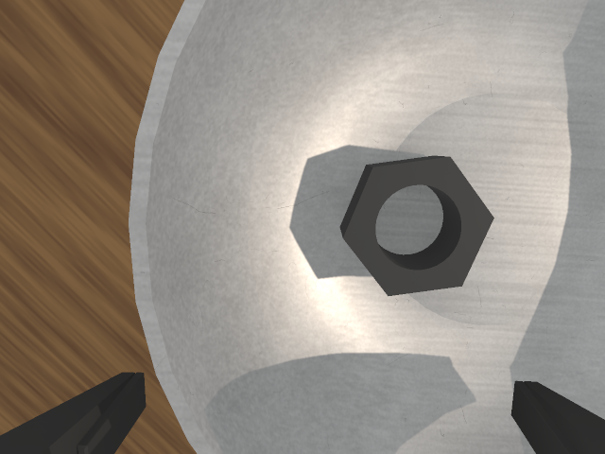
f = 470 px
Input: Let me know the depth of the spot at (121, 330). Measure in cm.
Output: Close to 14.4 cm.
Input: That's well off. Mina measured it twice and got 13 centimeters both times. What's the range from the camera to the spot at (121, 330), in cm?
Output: 13 cm.
